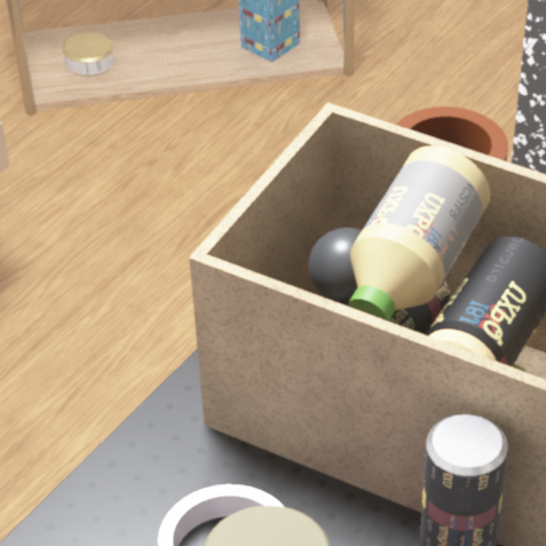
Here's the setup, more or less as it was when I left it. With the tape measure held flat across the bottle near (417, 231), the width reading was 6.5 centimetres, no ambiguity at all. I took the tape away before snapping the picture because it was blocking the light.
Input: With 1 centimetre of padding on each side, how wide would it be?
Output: That comes to 8.5 centimetres.
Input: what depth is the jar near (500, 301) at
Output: 109.6 centimetres from the camera.
